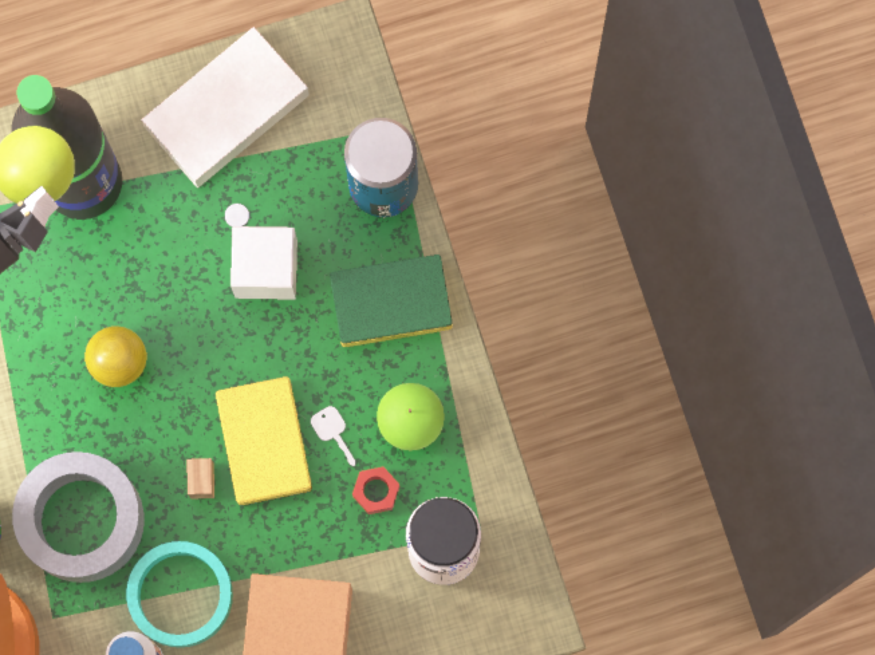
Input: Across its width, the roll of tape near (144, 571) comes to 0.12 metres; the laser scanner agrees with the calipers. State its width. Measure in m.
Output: 0.12 metres wide.
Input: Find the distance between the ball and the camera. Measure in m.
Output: The depth is 3.08 metres.
